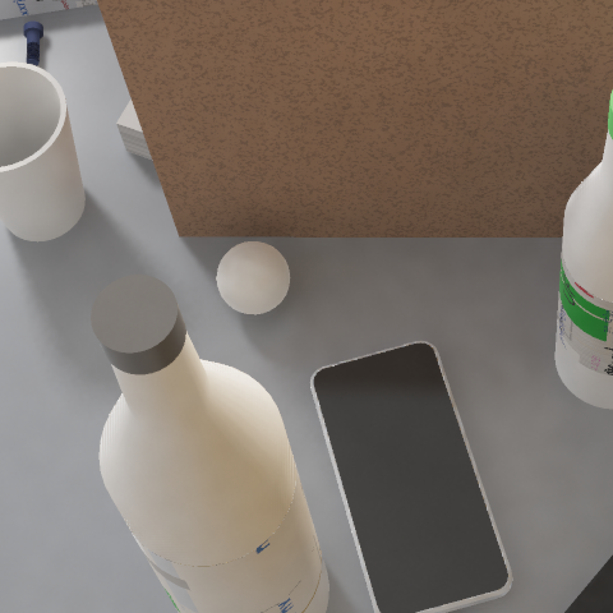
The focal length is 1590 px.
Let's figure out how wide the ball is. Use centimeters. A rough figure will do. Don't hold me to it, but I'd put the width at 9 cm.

approx. 4 cm

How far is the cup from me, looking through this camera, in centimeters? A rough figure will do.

approx. 91 cm

